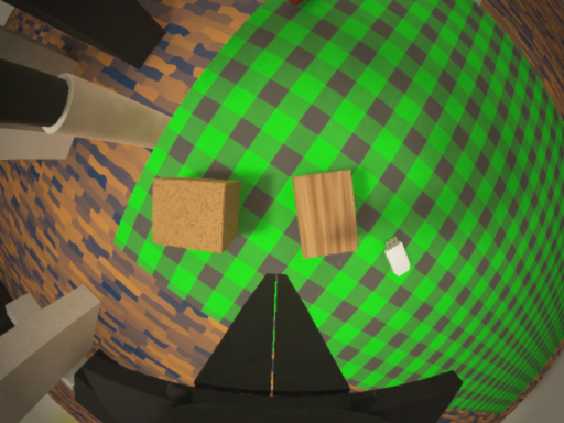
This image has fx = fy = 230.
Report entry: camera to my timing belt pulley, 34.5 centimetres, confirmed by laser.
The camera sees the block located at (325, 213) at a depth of 18 centimetres.
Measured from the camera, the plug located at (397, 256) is 22.1 centimetres away.
